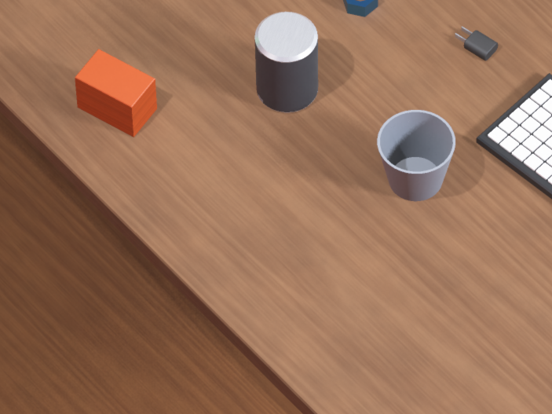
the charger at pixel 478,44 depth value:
529 centimetres
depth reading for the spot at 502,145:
521 centimetres
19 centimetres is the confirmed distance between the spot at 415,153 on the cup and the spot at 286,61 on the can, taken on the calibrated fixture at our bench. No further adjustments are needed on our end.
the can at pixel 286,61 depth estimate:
515 centimetres
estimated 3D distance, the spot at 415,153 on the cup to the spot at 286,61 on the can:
19 centimetres
